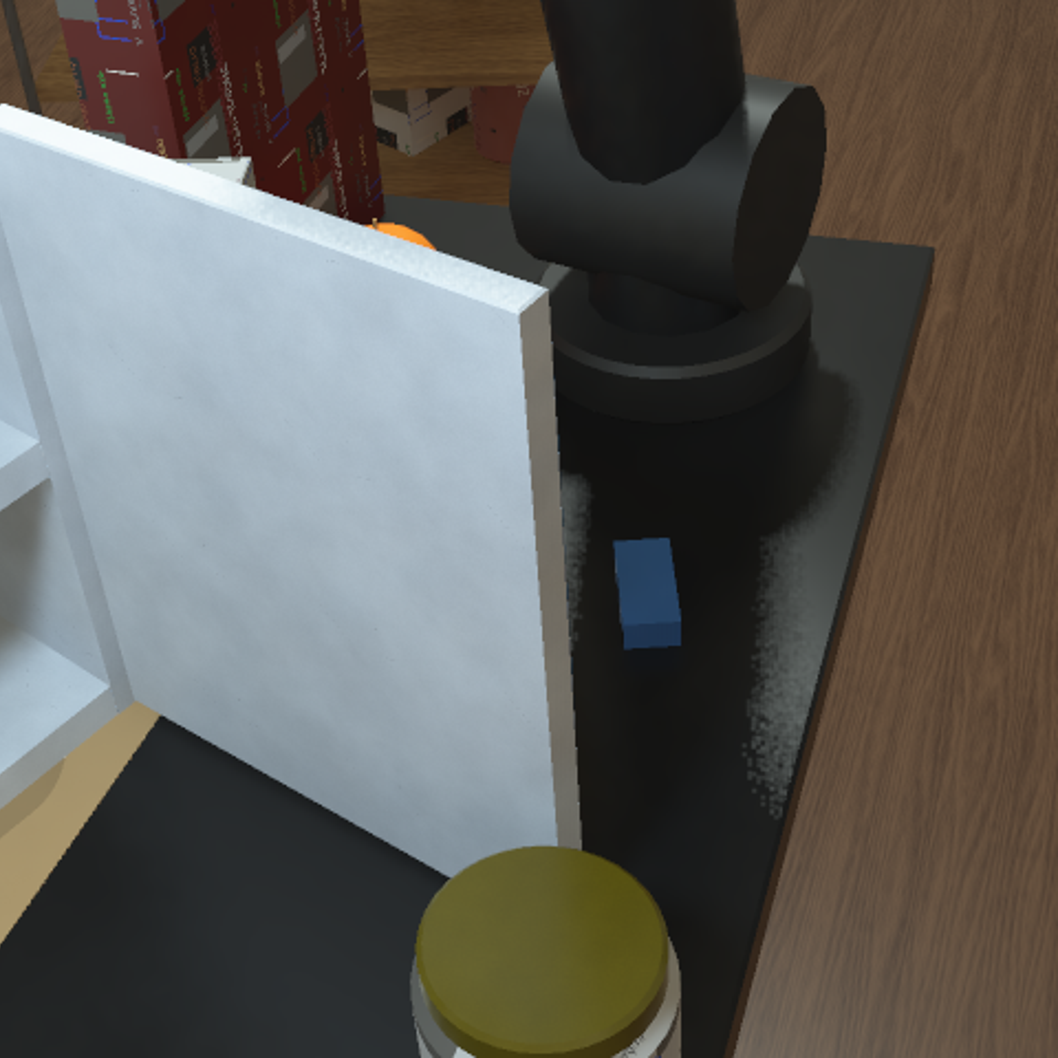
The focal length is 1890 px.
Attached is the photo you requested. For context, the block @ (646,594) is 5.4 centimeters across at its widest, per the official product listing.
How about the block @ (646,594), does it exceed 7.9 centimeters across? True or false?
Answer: false
